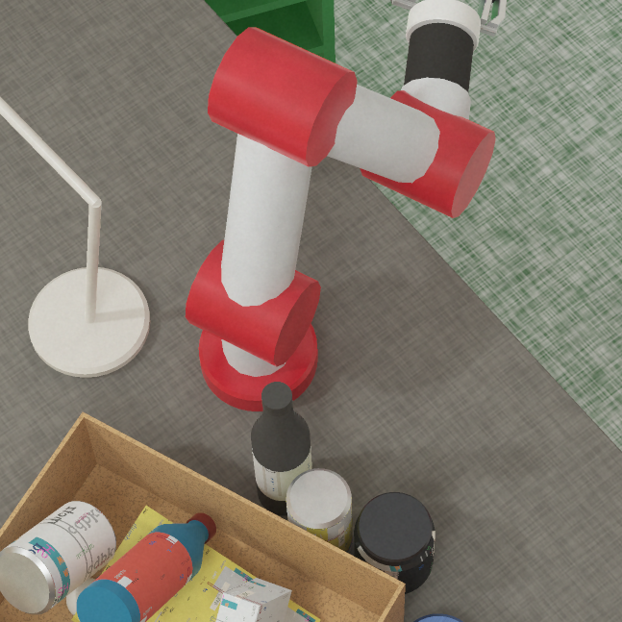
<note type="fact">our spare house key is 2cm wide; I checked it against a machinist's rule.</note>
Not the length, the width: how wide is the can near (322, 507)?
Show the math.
Distance from the camera ≈ 208.6 cm
Edge pixels: (289, 485), (351, 518)
Size in pixels = sqrt((351 - 289)^2 + (518 - 485)^2) = 70 px
Focal length ≈ 2070 px
True size = distance from the camera * size in pixels / focal length = 208.6 * 70 / 2070 = 7.1 cm
